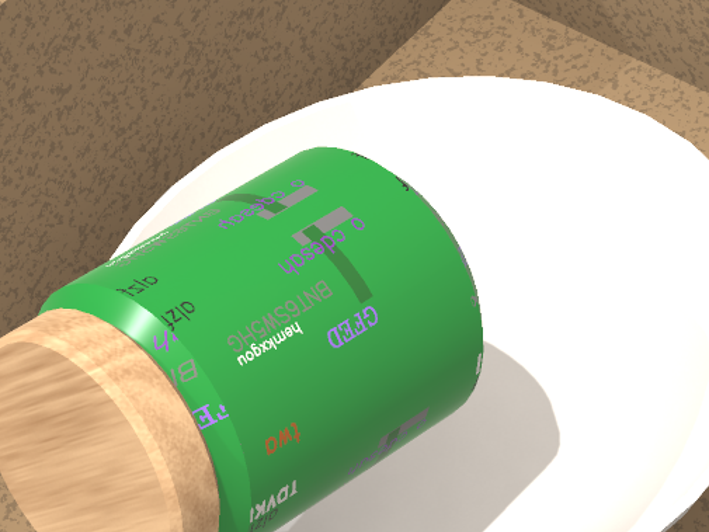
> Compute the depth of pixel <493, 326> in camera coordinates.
798 millimetres
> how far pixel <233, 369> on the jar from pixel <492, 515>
113 millimetres
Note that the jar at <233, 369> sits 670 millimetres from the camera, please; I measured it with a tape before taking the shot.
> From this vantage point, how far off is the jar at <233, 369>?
670 millimetres
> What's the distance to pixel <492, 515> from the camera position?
757 millimetres
